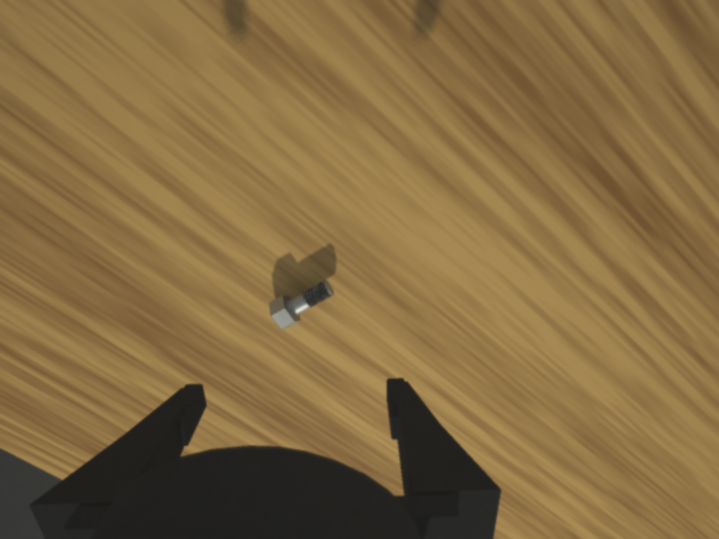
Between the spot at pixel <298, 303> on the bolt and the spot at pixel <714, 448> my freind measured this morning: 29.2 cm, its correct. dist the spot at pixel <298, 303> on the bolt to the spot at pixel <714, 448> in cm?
29.2 cm

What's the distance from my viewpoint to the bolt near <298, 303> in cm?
The camera is 21.4 cm from the bolt near <298, 303>.

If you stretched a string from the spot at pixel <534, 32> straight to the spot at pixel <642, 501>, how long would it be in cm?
Straight line: 31.4 cm.

